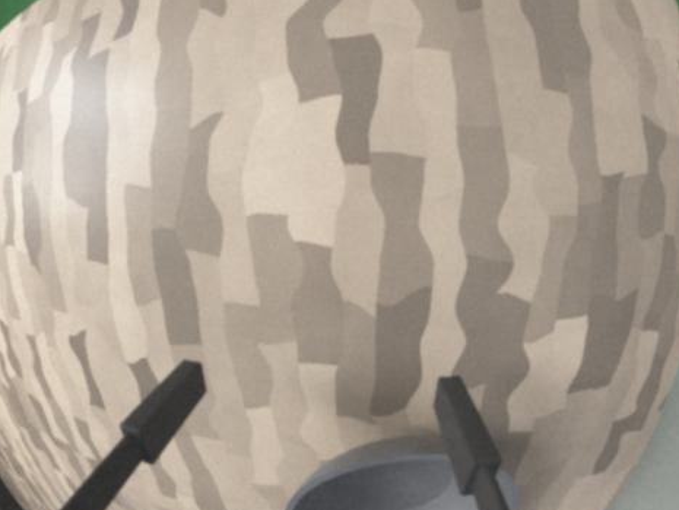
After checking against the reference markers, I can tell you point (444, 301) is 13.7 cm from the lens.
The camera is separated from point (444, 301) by 13.7 cm.
